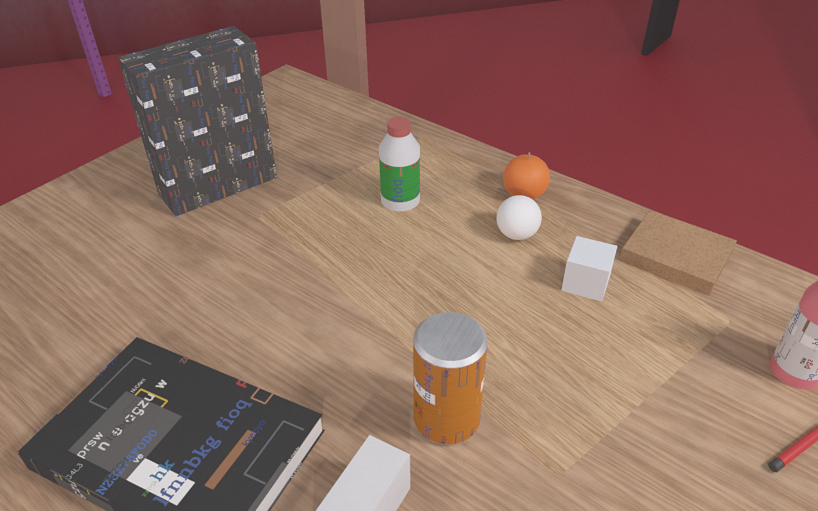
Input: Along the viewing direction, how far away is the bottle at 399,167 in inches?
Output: ~36.1 inches.
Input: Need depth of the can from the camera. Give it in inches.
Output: ~24.2 inches.
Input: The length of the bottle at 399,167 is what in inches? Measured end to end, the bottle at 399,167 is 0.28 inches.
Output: I think there's been a mix-up: it looks like 5.1 inches, not 0.28 inches.
